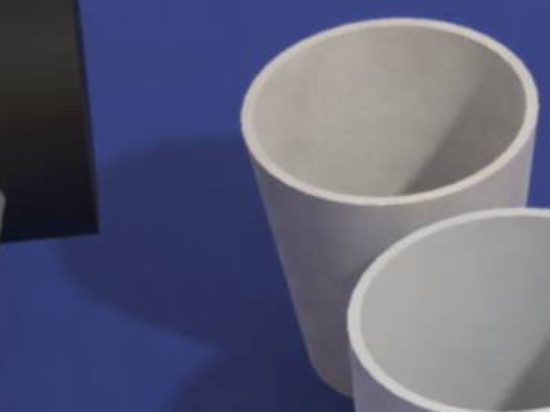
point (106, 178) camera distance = 5.9 ft
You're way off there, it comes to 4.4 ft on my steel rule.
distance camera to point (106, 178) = 4.4 ft
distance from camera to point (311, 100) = 4.2 ft
